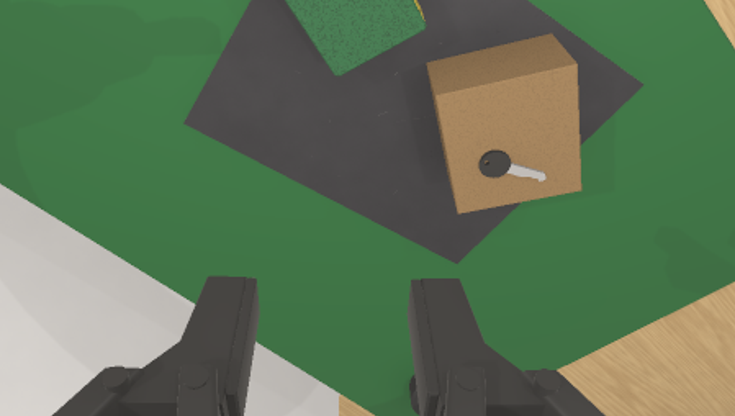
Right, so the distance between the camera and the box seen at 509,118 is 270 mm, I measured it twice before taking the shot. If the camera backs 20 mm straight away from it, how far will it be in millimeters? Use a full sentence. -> That comes to 290 mm.
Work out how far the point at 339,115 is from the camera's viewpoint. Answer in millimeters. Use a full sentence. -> The point at 339,115 sits 313 mm from the camera.
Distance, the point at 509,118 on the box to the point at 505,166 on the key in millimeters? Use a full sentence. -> The Euclidean distance from the point at 509,118 on the box to the point at 505,166 on the key measures 27 mm.
